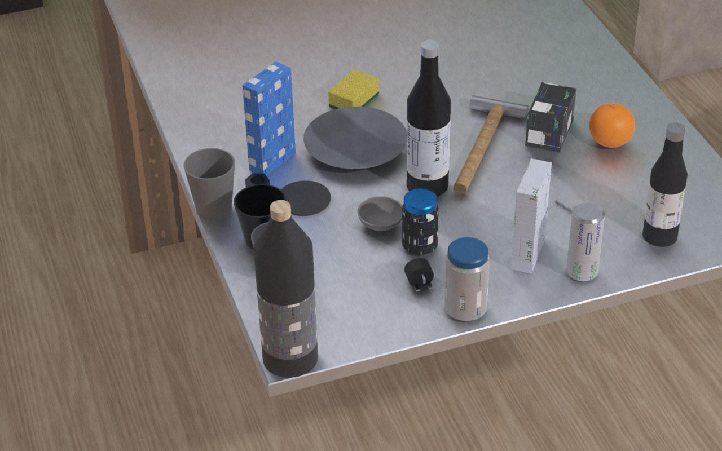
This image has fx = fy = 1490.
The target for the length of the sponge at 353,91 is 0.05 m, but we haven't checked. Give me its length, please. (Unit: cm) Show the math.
Distance ≈ 287.5 cm
Edge pixels: (334, 108), (373, 76)
Size in the image = √((373 - 334)² + (108 - 76)²) = 50 px
True size = distance · size in the image / focal length = 287.5 · 50 / 1490 = 9.6 cm
